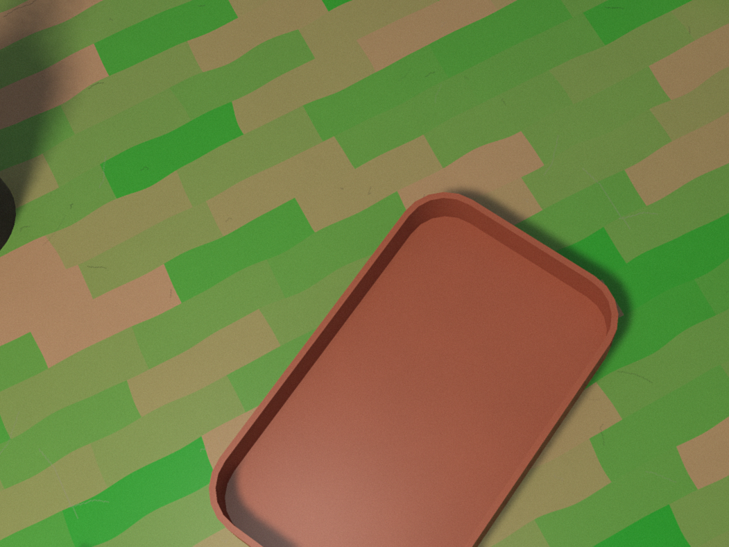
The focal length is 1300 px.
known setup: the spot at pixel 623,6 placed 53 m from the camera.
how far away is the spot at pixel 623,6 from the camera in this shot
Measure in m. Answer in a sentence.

That 53 m doesn't fit this picture. I'd estimate 0.912 m.

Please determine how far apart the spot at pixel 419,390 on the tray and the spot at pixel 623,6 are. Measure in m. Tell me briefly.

Straight line: 0.312 m.

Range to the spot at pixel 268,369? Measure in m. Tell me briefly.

Looks like 0.843 m.

